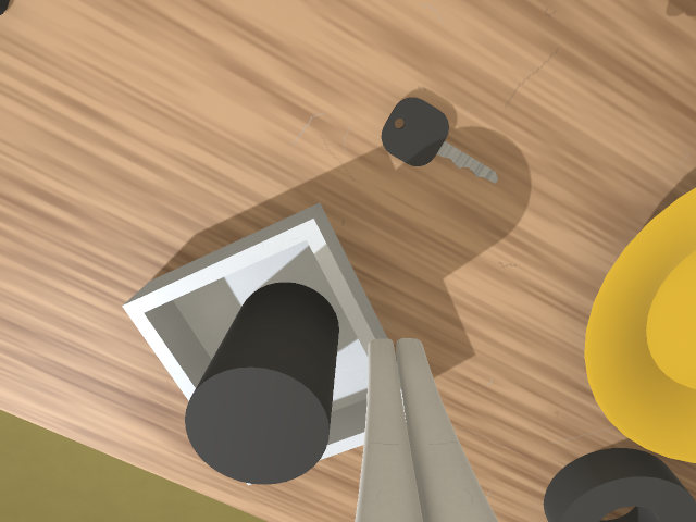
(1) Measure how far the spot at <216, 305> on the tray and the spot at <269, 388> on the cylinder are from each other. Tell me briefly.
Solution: Somewhere around 78 millimeters.
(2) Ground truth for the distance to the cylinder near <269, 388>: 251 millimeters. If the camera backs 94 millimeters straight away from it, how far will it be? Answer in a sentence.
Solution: It works out to 345 millimeters.
